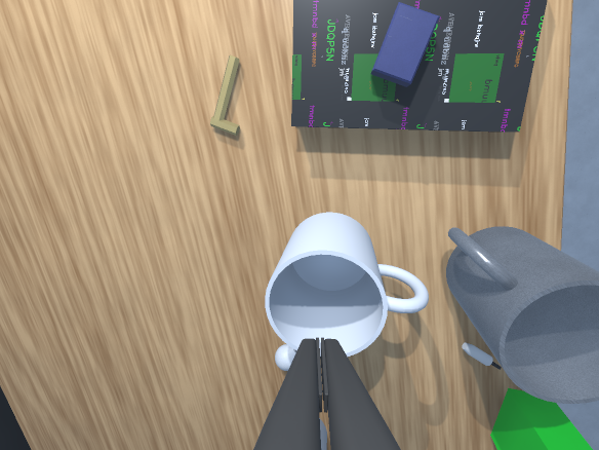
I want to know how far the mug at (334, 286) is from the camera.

I'd say 30.5 cm.

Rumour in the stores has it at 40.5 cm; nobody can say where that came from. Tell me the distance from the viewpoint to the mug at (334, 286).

Close to 30.5 cm.

